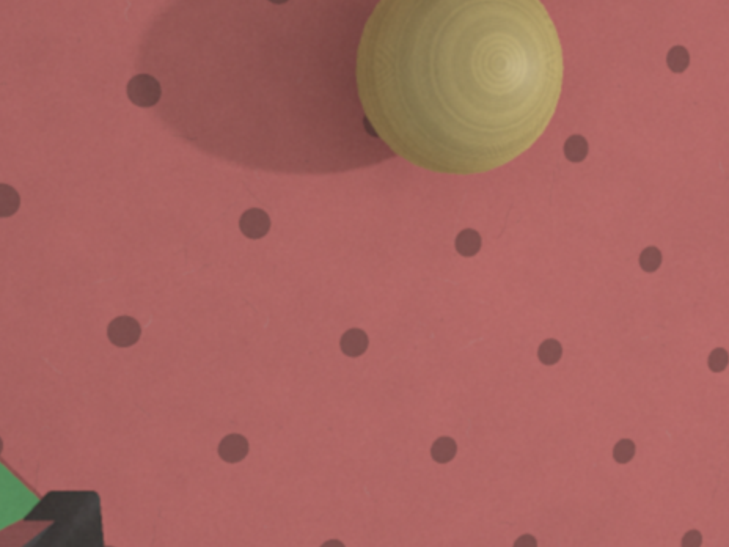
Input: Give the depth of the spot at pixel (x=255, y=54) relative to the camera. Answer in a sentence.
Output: The camera is 319 mm from the spot at pixel (x=255, y=54).
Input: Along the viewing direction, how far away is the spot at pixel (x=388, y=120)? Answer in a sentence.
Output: It's roughly 289 mm from the lens.
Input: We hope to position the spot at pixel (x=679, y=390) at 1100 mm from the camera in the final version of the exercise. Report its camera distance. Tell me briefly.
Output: 383 mm.
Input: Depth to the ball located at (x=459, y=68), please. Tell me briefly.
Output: Looks like 271 mm.
